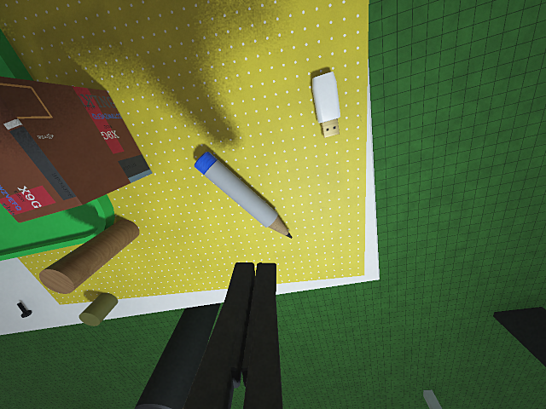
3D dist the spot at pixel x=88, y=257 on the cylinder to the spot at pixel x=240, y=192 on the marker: 13.2 centimetres
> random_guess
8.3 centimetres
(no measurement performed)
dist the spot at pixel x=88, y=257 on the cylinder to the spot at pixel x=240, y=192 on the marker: 13.2 centimetres
